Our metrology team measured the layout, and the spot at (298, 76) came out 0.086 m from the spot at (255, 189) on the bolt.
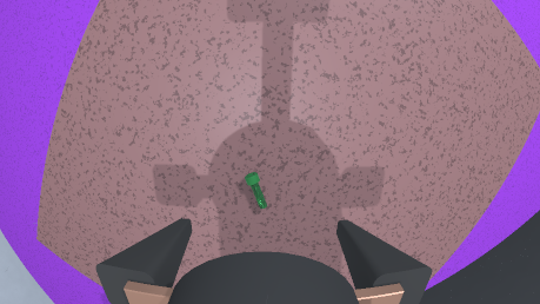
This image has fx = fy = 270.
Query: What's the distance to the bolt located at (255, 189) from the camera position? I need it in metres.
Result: About 0.197 m.
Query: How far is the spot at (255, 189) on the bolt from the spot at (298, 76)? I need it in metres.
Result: 0.086 m.
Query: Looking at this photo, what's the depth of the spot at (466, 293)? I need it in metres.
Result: About 0.469 m.
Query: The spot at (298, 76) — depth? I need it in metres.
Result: About 0.181 m.
